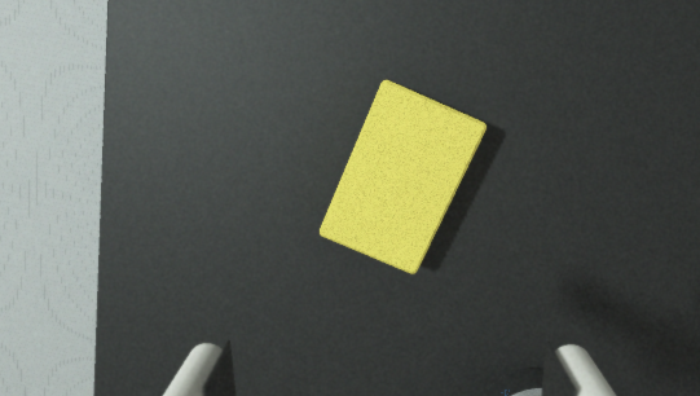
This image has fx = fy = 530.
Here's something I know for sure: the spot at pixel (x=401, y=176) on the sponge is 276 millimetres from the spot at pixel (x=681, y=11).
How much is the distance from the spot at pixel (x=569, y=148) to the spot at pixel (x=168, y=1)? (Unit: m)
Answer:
0.386m
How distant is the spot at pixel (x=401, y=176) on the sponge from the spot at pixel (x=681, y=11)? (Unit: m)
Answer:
0.276m
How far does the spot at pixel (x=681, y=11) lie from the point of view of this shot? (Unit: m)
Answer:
0.453m
